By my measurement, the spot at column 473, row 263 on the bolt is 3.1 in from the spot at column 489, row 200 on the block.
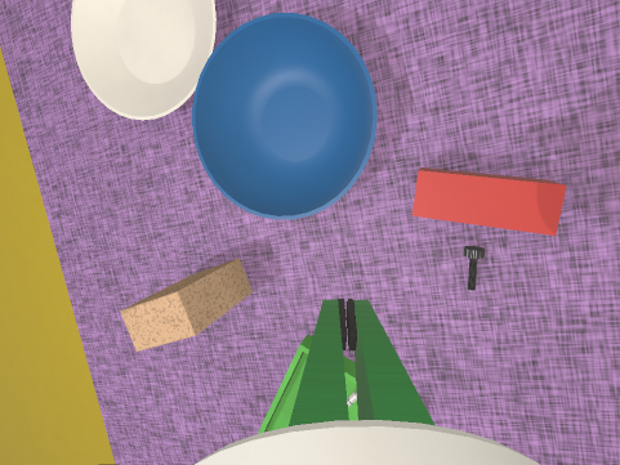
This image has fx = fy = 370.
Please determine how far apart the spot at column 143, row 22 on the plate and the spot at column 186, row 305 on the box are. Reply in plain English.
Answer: 13.6 in
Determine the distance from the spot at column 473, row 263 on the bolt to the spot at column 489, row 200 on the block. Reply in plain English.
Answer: I get 3.1 in.
